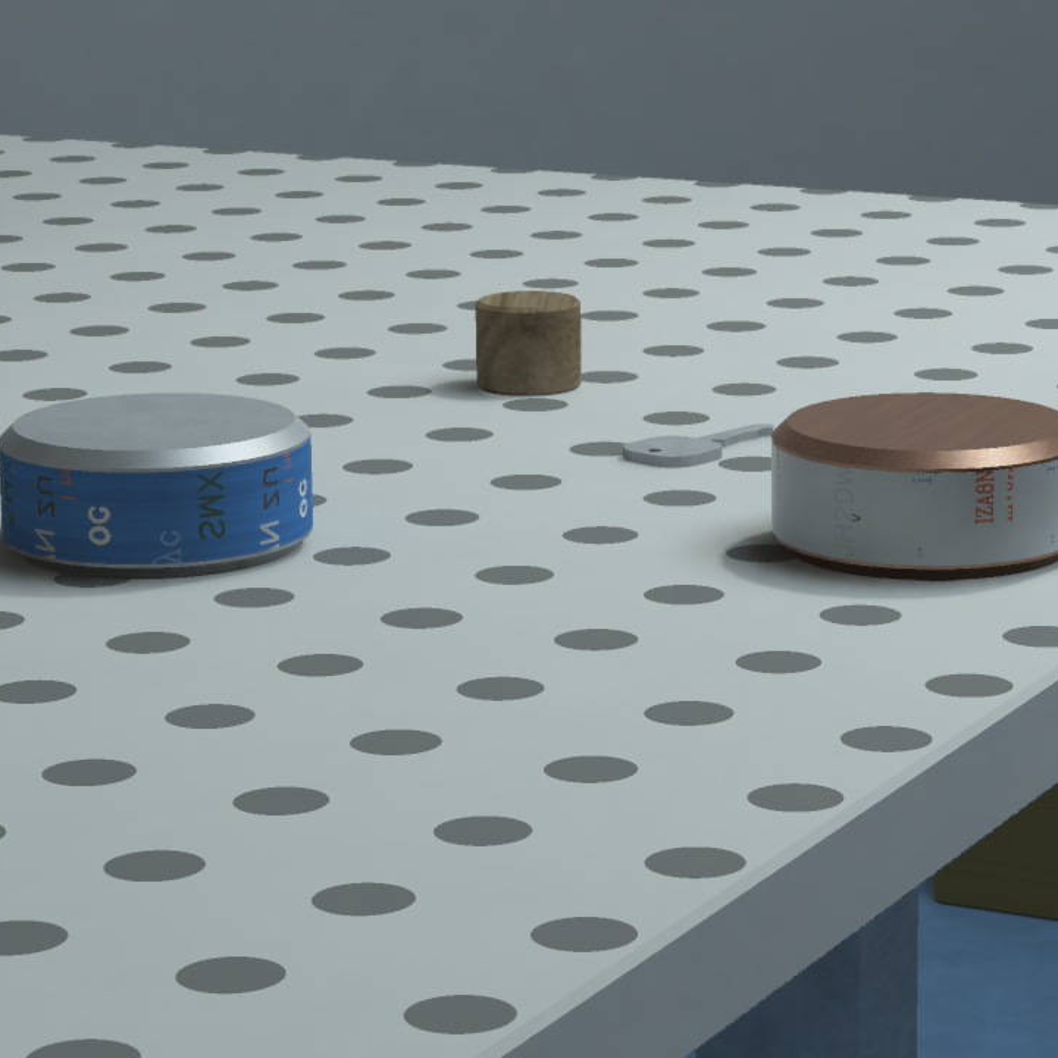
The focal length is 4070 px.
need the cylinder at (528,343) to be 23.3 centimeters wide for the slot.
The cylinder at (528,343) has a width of 3.3 centimeters.
